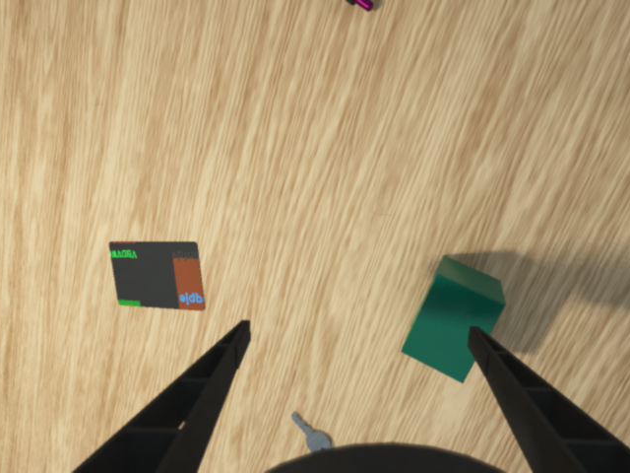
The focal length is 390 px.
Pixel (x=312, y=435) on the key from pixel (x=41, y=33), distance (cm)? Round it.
37

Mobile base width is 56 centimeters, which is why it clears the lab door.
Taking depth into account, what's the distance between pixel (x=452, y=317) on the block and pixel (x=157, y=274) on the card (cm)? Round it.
23

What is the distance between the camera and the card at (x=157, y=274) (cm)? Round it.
32

